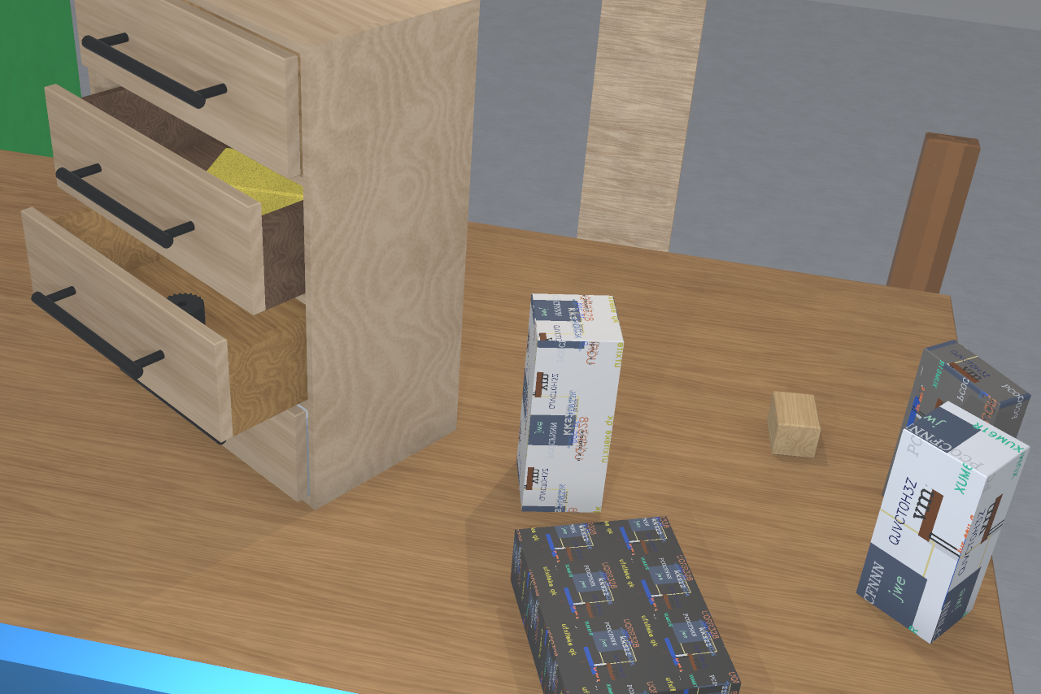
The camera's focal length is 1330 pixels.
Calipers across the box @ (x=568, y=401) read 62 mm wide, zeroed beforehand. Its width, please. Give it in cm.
The width of the box @ (x=568, y=401) is 6.2 cm.
